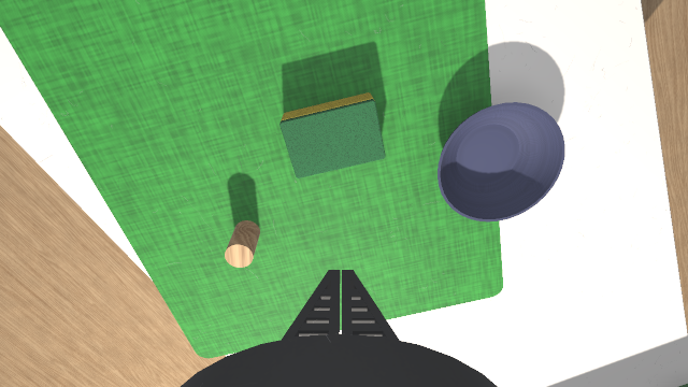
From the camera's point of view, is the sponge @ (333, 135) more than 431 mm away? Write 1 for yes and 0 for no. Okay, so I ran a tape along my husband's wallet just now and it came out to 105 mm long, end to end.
0
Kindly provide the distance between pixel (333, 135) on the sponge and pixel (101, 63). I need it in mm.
235 mm
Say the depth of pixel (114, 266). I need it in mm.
1353 mm
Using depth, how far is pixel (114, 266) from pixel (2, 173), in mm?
444 mm
